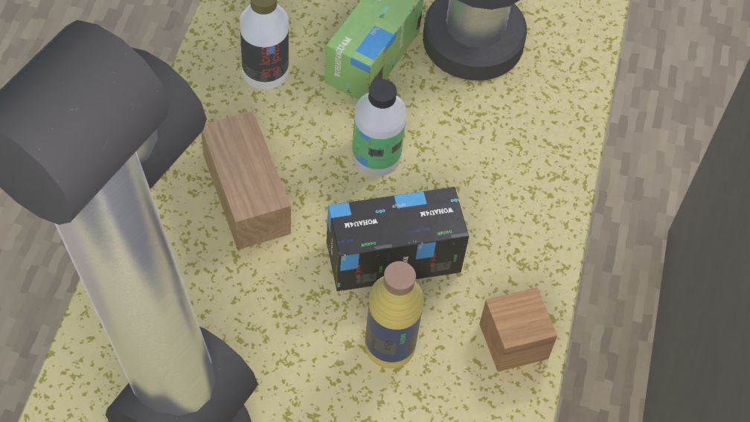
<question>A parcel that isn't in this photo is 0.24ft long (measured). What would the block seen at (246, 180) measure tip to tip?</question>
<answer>0.5ft.</answer>
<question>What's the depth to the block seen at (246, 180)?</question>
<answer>4.6ft.</answer>
